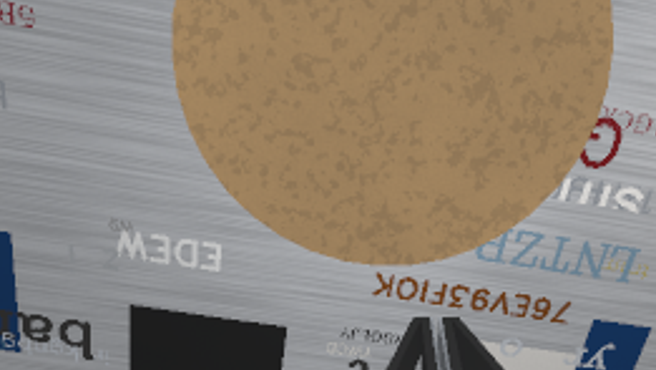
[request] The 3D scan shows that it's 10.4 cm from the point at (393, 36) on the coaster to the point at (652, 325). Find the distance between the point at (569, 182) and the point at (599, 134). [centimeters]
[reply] 1.3 cm
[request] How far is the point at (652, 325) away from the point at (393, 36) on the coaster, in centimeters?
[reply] 10.4 cm
